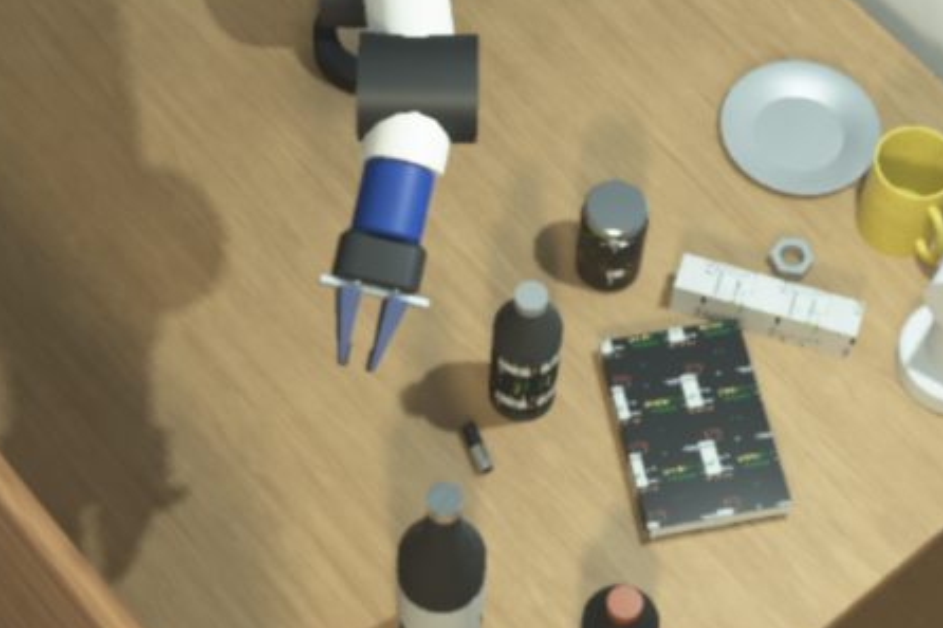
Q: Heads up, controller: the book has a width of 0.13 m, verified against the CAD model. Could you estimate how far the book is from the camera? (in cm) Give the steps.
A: Physical span = 13.0 cm (from the question)
Endpoints: (622, 446), (763, 410)
Span in pixels = √((763 − 622)² + (446 − 410)²) = 146 px
Focal length ≈ 2420 px
Distance from the camera = focal length × physical span ÷ span in pixels = 2420 × 13.0 ÷ 146 = 215.5 cm
